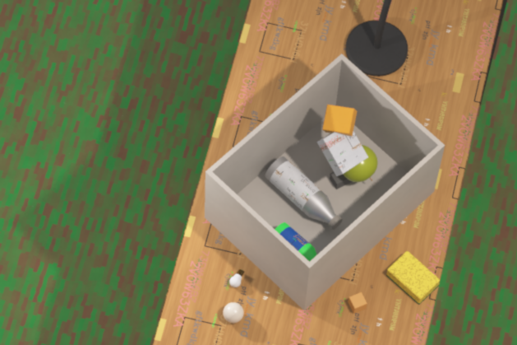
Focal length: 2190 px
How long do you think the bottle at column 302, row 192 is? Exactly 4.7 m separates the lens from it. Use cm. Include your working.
Distance = 470.0 cm (as stated)
Edges: (272, 164), (338, 225)
Apparent size = √((338 − 272)² + (225 − 164)²) = 90 px
True size = distance × apparent size ÷ focal length = 470.0 × 90 ÷ 2190 = 19.3 cm
